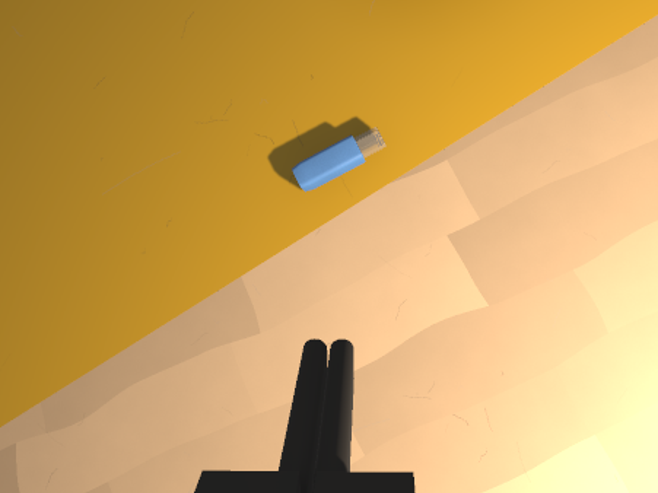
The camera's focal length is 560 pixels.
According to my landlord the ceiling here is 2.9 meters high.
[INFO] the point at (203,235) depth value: 0.351 meters.
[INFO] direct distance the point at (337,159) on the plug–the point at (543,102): 0.127 meters.
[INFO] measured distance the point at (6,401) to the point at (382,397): 0.234 meters.
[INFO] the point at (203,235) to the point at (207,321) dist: 0.053 meters.
